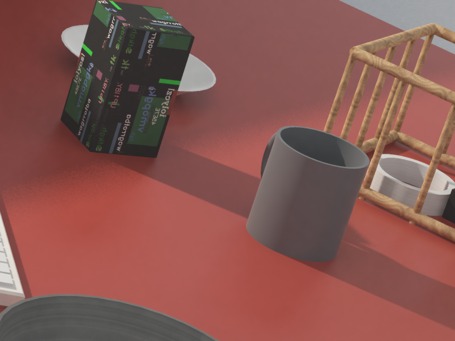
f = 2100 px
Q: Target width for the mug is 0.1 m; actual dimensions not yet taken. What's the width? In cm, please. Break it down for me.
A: Distance ≈ 190.2 cm
Edge pixels: (261, 178), (352, 210)
Apparent size = √((352 - 261)² + (210 - 178)²) = 96 px
Physical size = distance × apparent size / focal length = 190.2 × 96 / 2100 = 8.7 cm
